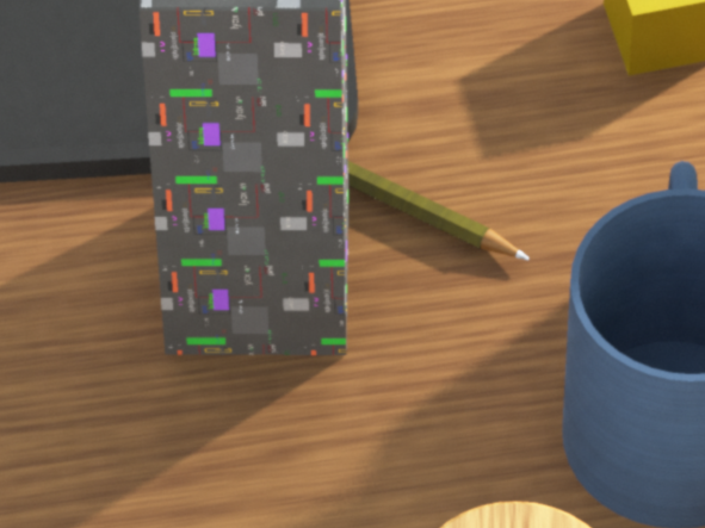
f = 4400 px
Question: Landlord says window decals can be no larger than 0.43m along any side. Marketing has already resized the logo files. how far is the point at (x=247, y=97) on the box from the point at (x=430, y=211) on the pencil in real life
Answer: About 0.18m.

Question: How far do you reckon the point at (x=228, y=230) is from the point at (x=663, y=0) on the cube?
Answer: About 0.23m.

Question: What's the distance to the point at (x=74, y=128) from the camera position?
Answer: About 1.78m.

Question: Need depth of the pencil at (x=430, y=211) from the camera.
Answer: About 1.74m.

